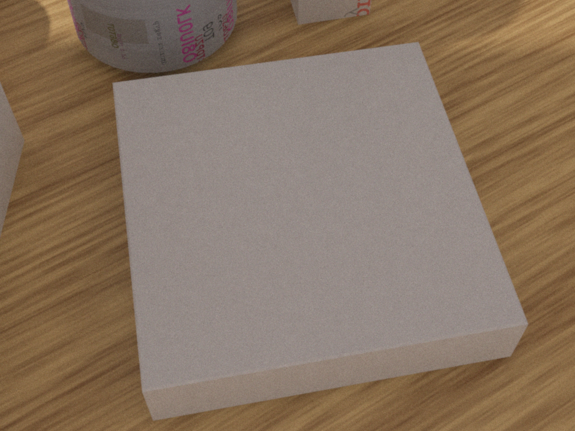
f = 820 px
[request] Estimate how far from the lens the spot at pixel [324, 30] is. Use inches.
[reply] Its depth is about 15.6 in.
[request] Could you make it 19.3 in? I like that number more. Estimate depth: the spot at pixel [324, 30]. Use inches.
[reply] Maybe 15.6 in.
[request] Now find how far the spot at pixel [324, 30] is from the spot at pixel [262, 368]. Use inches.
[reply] Somewhere around 7.6 in.
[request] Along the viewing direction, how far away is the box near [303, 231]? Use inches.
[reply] Close to 11.8 in.
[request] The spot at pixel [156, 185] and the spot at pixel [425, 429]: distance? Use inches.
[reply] Straight line: 5.2 in.
